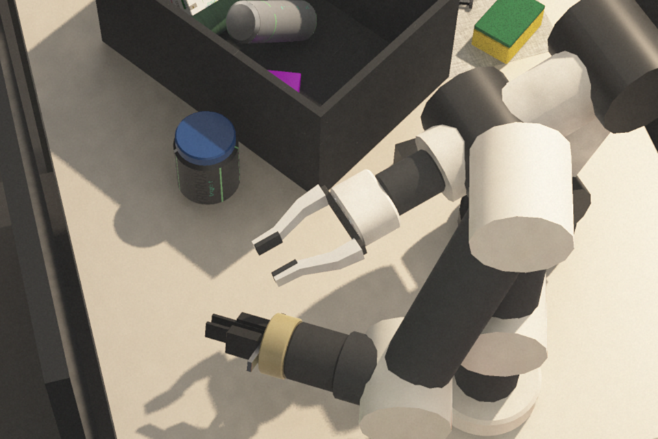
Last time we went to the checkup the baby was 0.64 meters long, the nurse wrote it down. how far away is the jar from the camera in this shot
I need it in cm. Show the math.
Actual span ≈ 7.6 cm
Edges: (175, 159), (239, 156)
Apparent span = √((239 − 175)² + (159 − 156)²) = 64 px
Focal length ≈ 1520 px
Depth = focal length × actual span ÷ apparent span = 1520 × 7.6 ÷ 64 = 180.5 cm
